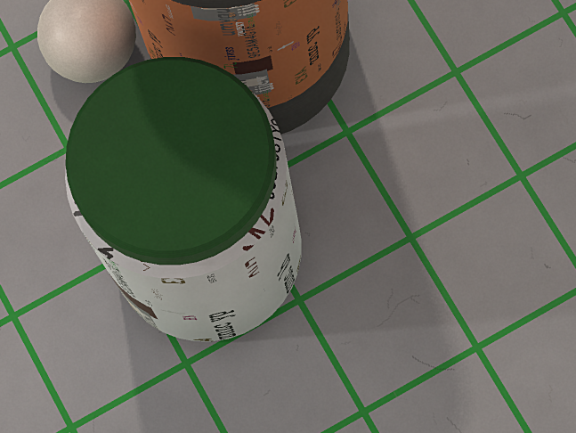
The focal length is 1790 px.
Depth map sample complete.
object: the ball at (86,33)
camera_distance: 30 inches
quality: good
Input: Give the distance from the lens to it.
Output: It's 30 inches, as stated.
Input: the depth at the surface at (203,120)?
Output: 25.2 inches.
